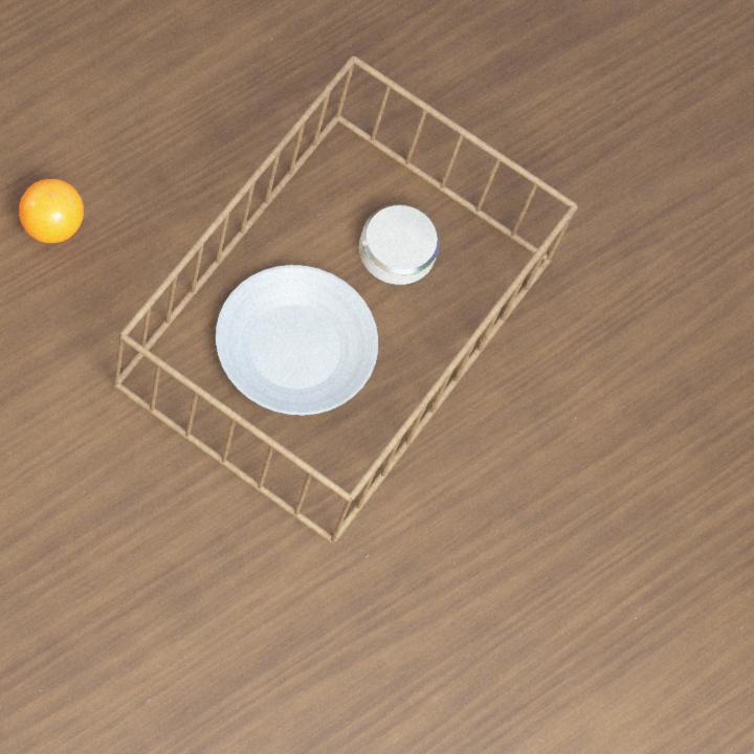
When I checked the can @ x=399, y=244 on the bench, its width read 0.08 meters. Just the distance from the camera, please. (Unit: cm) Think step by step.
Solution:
Actual span ≈ 8.0 cm (your figure)
Edge pixels: (363, 232), (435, 256)
Span in pixels = √((435 − 363)² + (256 − 232)²) = 76 px
Focal length ≈ 2390 px
Depth = focal length × actual span ÷ span in pixels = 2390 × 8.0 ÷ 76 = 251.6 cm
